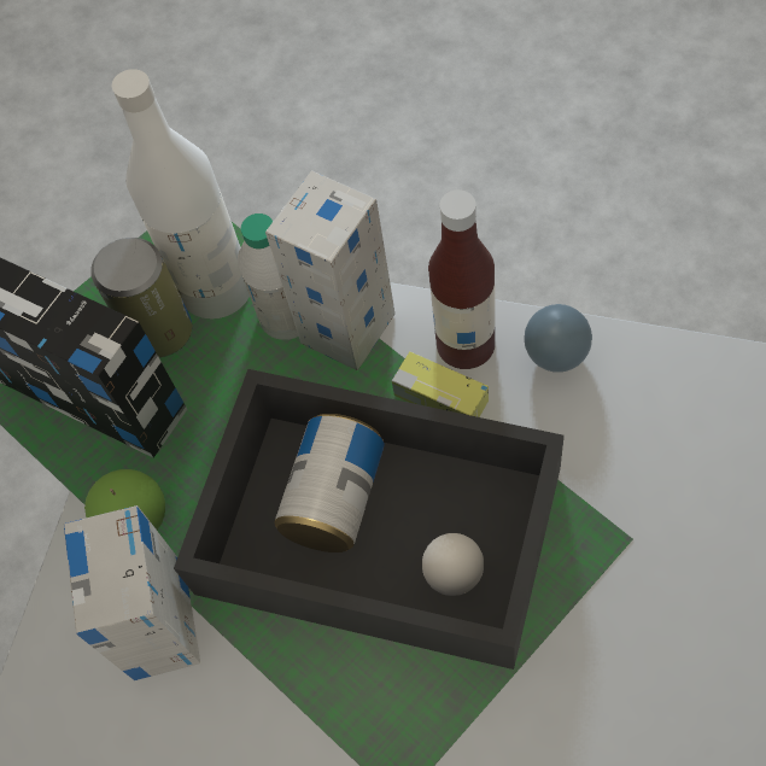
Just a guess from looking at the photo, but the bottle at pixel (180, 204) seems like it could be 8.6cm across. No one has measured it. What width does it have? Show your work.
Distance ≈ 101.4 cm
Opposite edges: (139, 210), (214, 175)
Size in the image = √((214 − 139)² + (210 − 175)²) = 83 px
Focal length ≈ 1140 px
True size = distance × size in the image ÷ focal length = 101.4 × 83 ÷ 1140 = 7.4 cm
